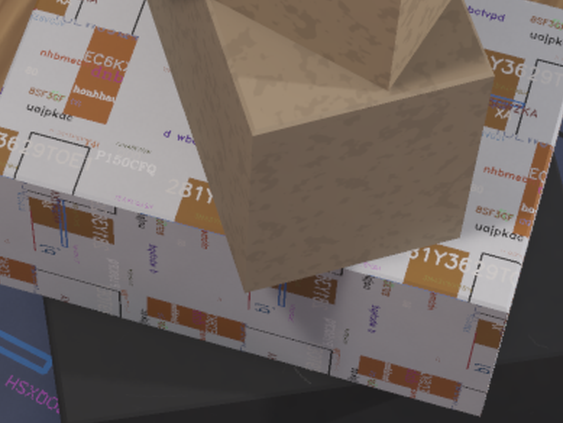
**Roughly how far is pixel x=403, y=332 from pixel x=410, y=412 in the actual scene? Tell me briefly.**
Around 5.8 cm.

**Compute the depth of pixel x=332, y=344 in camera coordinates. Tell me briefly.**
It's about 58.7 cm away.

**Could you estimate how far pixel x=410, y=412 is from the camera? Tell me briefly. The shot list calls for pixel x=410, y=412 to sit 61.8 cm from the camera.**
62.4 cm or so.

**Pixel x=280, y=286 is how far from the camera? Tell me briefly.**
Estimated at 56.9 cm.

